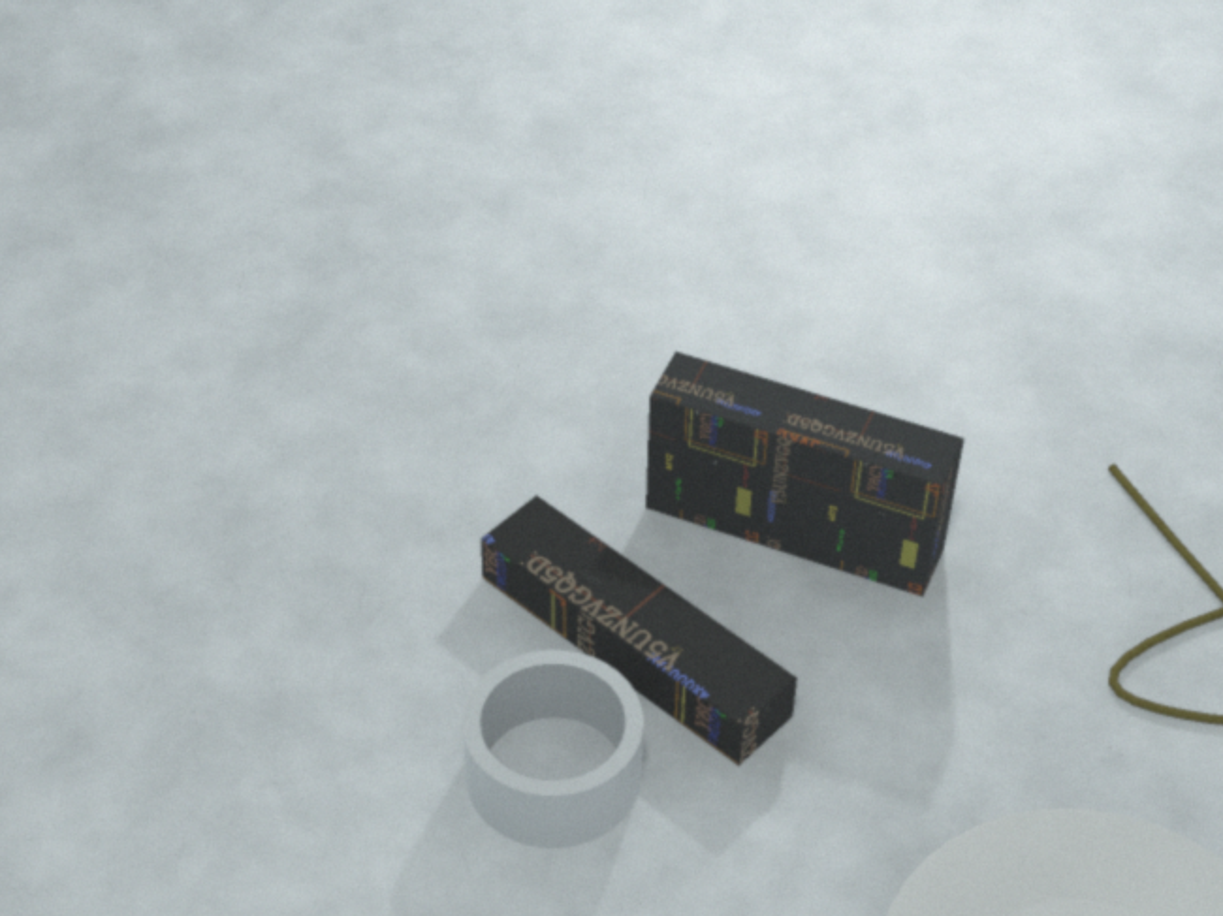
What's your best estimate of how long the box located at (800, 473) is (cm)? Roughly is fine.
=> Probably 18 cm.
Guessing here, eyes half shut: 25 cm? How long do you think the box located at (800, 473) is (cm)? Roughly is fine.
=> around 18 cm
